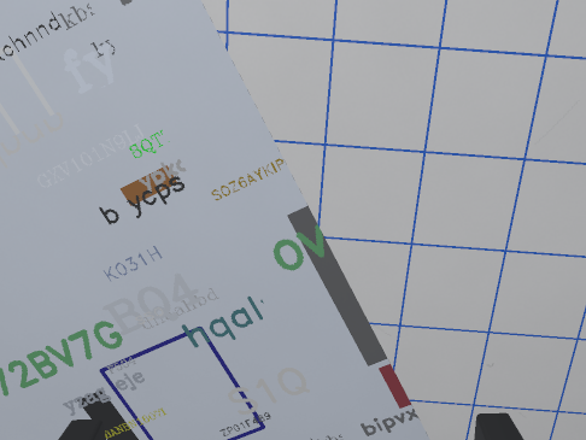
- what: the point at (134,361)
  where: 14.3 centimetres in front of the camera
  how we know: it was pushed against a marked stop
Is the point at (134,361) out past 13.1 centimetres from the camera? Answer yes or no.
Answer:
Yes
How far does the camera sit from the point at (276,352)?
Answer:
14 centimetres
